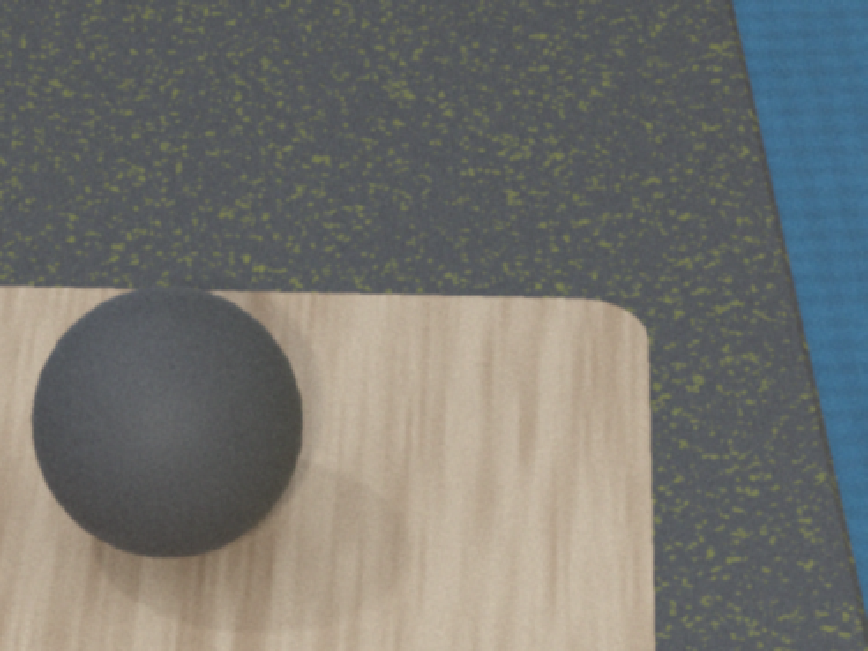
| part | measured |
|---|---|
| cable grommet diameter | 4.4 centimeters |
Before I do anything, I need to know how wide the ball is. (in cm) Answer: 5.6 centimeters
